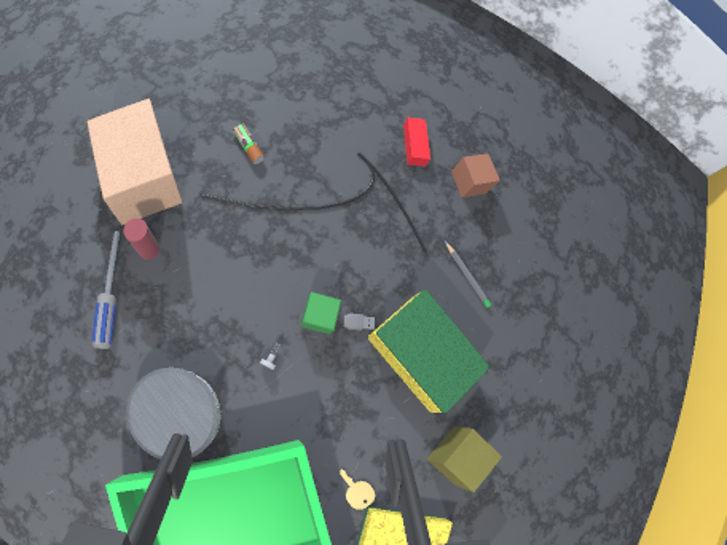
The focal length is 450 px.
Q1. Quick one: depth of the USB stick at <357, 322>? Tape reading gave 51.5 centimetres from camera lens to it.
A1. 51.5 centimetres

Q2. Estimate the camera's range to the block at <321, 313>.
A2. 48.4 centimetres

